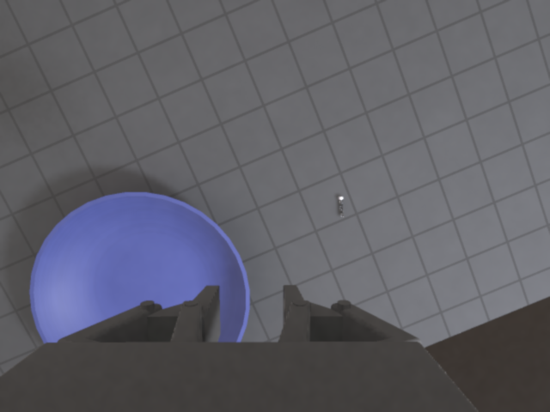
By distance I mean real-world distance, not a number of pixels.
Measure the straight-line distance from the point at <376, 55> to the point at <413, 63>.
3.1 centimeters
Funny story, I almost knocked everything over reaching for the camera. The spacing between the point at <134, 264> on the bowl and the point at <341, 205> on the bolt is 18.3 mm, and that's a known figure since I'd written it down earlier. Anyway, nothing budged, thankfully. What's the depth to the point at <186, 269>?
28.4 centimeters
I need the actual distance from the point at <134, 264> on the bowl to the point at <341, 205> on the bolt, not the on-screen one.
That 18.3 mm doesn't fit this picture. I'd estimate 18.3 centimeters.
